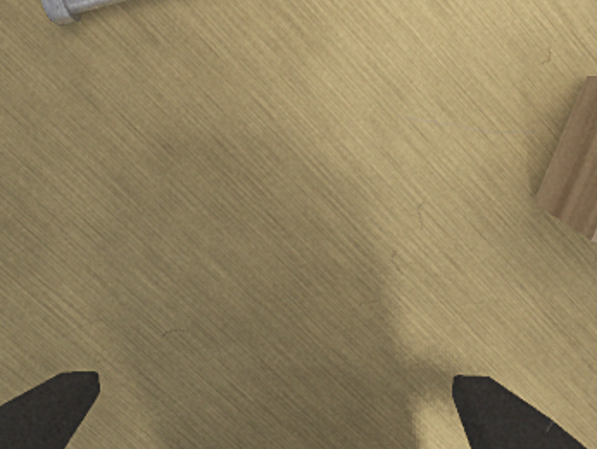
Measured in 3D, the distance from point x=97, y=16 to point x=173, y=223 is 5.4 centimetres.
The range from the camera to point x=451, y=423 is 15.7 centimetres.
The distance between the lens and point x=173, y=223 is 14.3 centimetres.
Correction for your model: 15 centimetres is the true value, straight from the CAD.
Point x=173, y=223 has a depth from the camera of 15 centimetres.
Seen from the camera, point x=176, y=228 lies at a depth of 15 centimetres.
